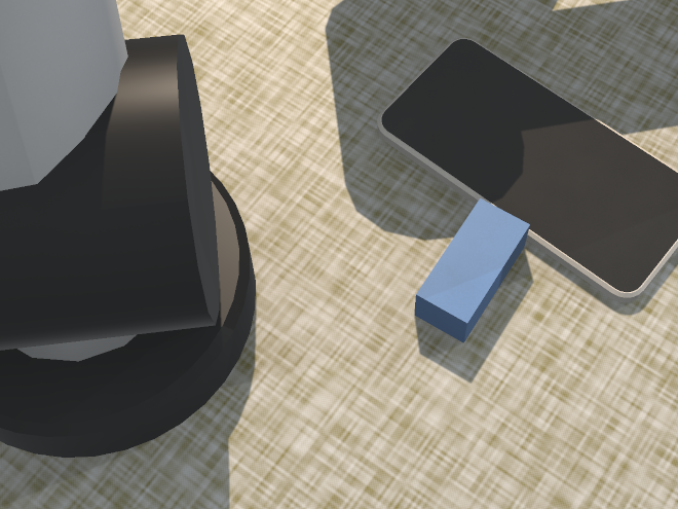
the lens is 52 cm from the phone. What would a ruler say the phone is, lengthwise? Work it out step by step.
Depth = 52.0 cm (from the question)
Opposite edges: (417, 76), (672, 253)
Size in the image = √((672 - 417)² + (253 - 76)²) = 310 px
Focal length ≈ 1130 px
True size = depth × size in the image / focal length = 52.0 × 310 / 1130 = 14.3 cm
